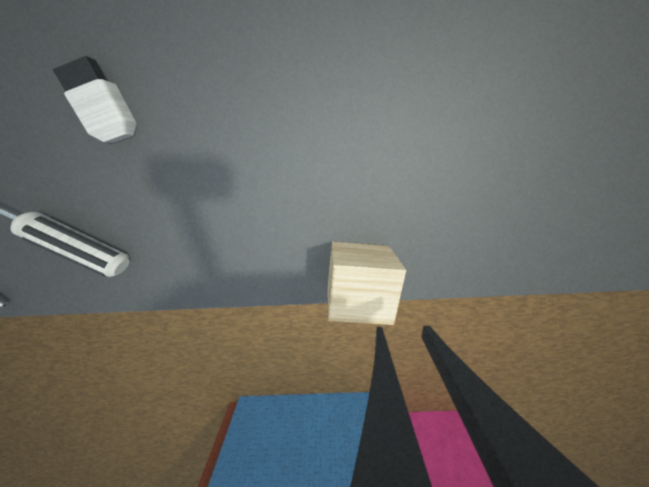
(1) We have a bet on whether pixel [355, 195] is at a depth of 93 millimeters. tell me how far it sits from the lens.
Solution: approx. 170 millimeters
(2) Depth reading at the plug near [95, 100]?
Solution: approx. 137 millimeters
